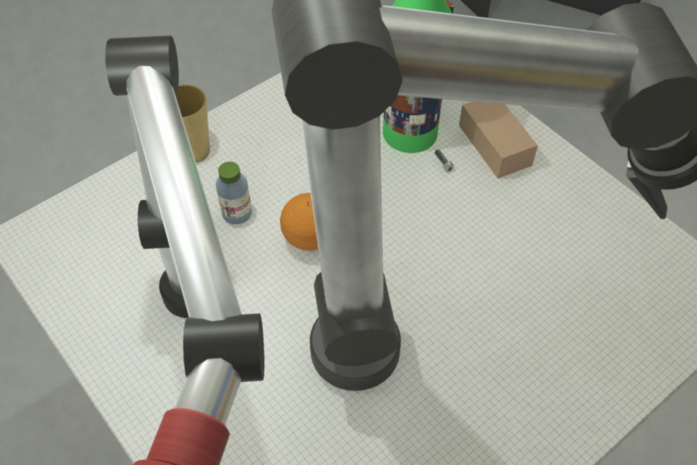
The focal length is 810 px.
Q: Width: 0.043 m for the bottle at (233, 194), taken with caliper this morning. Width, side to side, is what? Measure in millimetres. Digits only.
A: 43
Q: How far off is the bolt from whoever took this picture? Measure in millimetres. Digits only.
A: 1226
